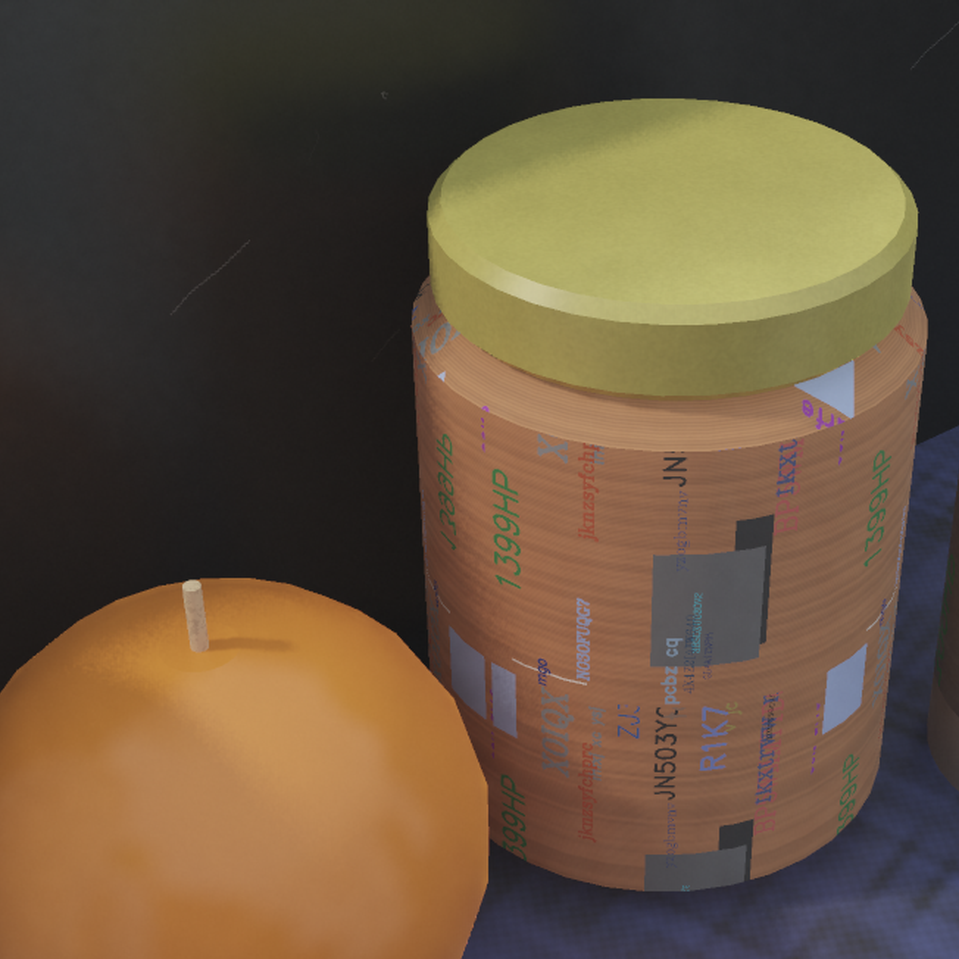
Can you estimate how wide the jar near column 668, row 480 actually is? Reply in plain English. 7.4 centimetres, roughly.
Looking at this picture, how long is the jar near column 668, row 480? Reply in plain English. around 12.6 centimetres
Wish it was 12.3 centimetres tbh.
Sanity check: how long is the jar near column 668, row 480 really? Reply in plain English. 12.6 centimetres, roughly.
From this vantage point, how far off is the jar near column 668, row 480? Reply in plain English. 28.1 centimetres, roughly.
